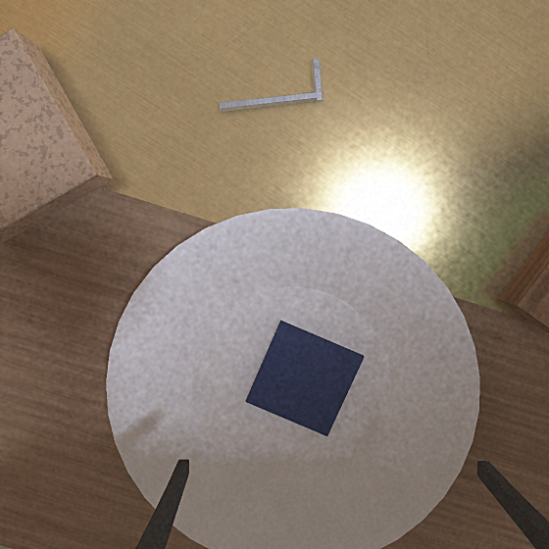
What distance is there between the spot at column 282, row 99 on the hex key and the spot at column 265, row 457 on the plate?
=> They're about 8.5 inches apart.
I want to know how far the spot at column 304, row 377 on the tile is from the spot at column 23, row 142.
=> The distance is about 8.2 inches.
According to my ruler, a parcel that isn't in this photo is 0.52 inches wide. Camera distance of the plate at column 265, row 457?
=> Depth: 11.1 inches.
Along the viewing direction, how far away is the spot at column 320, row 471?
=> The depth is 11.1 inches.
